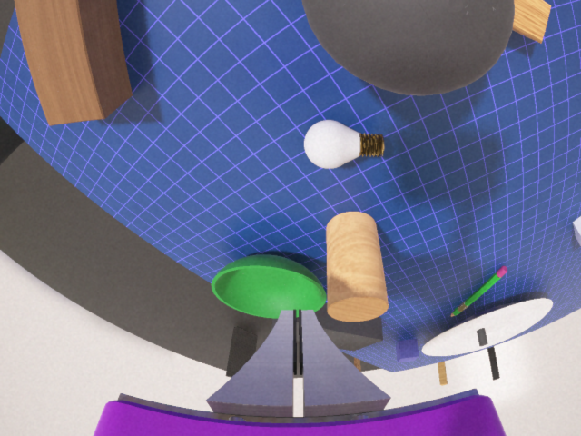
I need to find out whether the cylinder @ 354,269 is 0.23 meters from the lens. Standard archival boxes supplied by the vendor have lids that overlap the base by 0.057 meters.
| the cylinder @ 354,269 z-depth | 0.146 meters |
